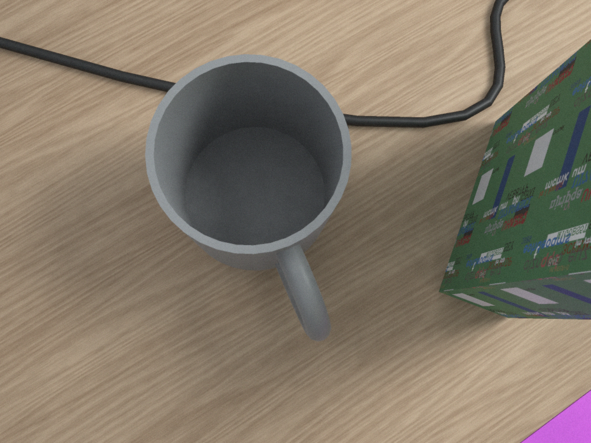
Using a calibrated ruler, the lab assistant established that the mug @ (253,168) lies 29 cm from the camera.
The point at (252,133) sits 29.3 cm from the camera.
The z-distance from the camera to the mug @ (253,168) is 29 cm.
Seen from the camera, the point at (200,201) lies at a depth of 28.6 cm.
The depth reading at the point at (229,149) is 29.1 cm.
